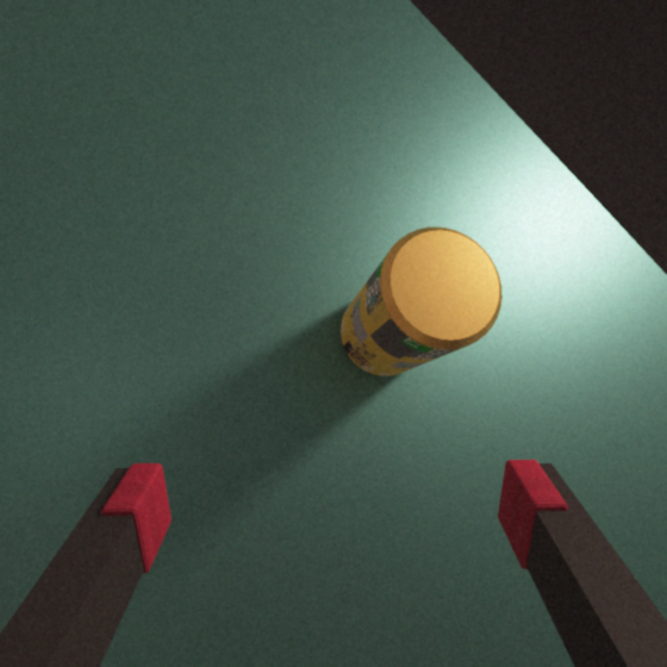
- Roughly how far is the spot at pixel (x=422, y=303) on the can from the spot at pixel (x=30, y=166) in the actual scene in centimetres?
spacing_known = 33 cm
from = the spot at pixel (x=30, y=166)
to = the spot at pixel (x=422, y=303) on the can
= 33
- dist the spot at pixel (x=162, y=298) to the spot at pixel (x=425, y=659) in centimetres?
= 33.3
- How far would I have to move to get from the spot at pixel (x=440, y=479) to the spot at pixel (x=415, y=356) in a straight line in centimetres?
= 13.7
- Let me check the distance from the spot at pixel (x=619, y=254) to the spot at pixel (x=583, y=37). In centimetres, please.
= 177
